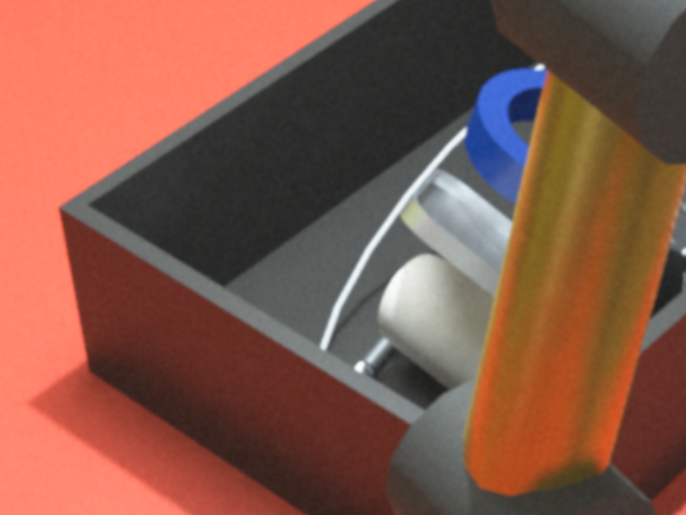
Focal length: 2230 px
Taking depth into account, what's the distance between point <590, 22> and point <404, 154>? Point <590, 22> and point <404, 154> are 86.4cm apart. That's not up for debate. 86.4cm
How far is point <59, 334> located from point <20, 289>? 6.4cm
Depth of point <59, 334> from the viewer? 172.8cm
